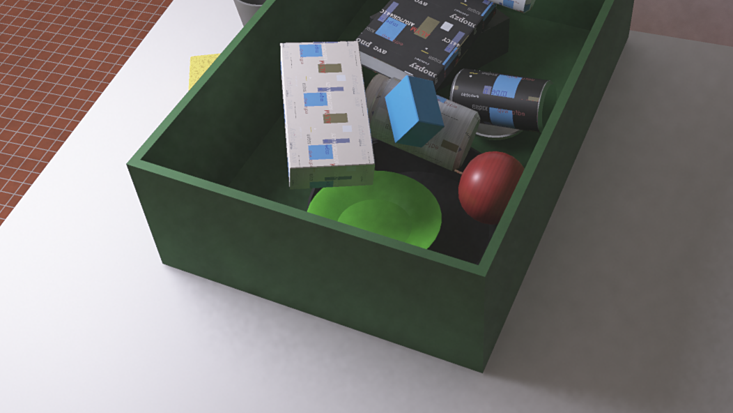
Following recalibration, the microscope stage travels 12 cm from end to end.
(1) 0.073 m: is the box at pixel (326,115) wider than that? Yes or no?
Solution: yes
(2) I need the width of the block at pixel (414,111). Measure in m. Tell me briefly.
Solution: Looks like 0.057 m.
